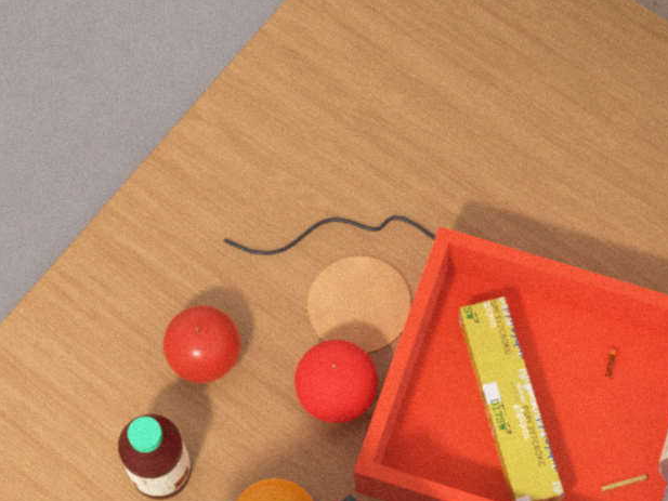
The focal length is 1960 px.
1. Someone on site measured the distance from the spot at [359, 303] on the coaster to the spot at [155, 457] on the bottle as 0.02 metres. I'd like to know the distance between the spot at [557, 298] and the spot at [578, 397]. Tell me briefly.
~0.1 metres
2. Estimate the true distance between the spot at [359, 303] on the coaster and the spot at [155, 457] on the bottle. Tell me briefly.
Roughly 0.28 metres. The 0.02 metres figure must have the wrong number or unit.
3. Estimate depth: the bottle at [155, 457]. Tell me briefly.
It's 1.8 metres away.
